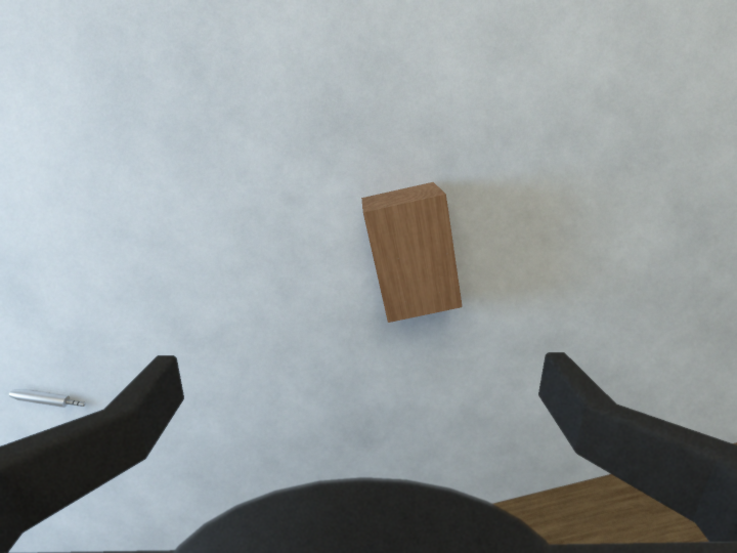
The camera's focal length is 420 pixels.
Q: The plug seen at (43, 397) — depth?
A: approx. 32.4 centimetres
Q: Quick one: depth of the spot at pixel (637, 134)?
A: approx. 27.2 centimetres
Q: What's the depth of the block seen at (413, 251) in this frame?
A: approx. 25.4 centimetres
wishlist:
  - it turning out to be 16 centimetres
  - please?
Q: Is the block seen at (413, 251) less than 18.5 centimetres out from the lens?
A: no
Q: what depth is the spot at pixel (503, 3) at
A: approx. 24.1 centimetres
